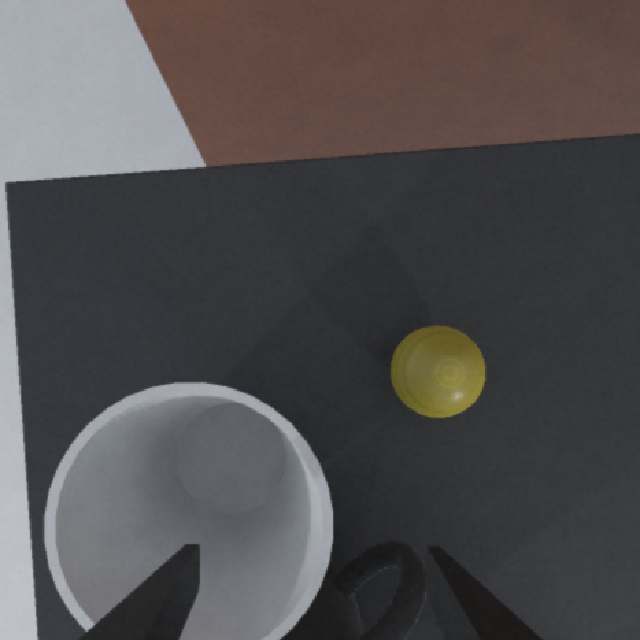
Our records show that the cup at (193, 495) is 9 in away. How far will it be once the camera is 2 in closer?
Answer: 7 in.
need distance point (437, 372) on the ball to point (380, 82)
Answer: 25 in.
